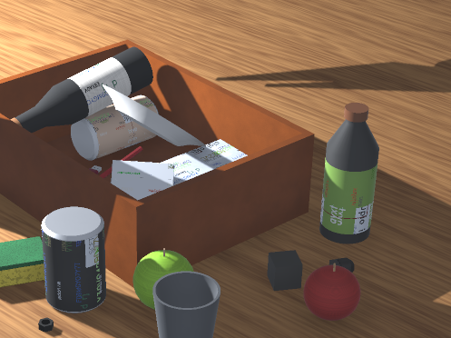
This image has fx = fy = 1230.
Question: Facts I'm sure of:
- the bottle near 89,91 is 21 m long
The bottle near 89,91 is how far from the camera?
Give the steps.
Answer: 21 m can't be right, so I'll go by the picture.
Actual span ≈ 21.4 cm
Opposite edges: (20, 126), (149, 62)
Span in the image = √((149 − 20)² + (126 − 62)²) = 144 px
Depth = focal length × actual span / span in the image = 1230 × 21.4 / 144 = 182.8 cm
